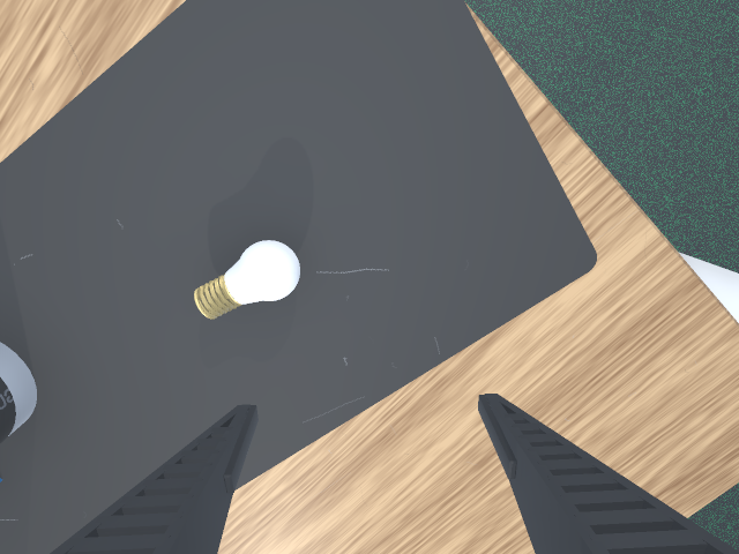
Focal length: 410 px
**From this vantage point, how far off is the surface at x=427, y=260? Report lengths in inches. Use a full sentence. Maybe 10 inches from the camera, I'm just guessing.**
The z-distance from the camera to the surface at x=427, y=260 is 8.1 inches.

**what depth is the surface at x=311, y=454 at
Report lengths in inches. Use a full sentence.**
The surface at x=311, y=454 has a depth from the camera of 9.6 inches.

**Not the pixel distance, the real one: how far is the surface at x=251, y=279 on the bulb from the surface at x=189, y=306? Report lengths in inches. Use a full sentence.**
The distance from the surface at x=251, y=279 on the bulb to the surface at x=189, y=306 is 2.1 inches.

